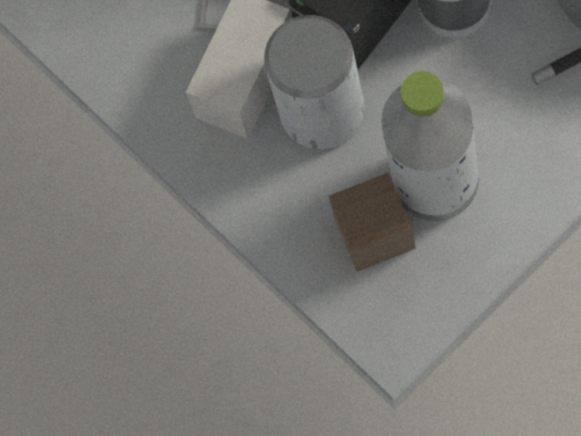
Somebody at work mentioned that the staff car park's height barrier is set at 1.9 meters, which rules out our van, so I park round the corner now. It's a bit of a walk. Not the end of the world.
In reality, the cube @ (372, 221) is 0.05 meters wide.
